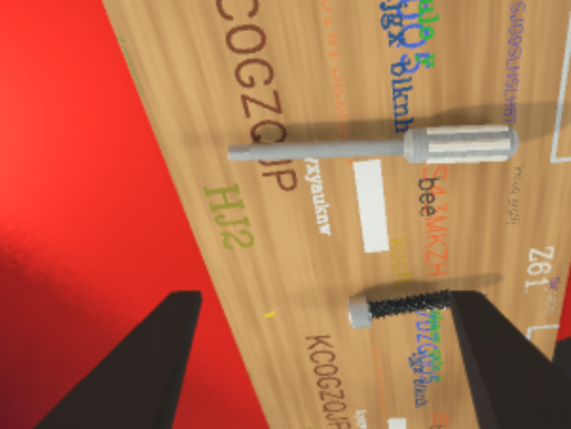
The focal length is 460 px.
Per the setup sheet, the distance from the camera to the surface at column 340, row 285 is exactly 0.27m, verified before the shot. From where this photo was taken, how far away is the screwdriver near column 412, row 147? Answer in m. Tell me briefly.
It's 0.196m away.
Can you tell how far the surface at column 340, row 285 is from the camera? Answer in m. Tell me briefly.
It's 0.27m.
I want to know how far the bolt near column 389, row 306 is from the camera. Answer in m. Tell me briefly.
The depth is 0.261m.
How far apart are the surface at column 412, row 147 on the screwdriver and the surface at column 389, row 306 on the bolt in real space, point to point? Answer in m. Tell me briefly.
It comes to 0.105m.
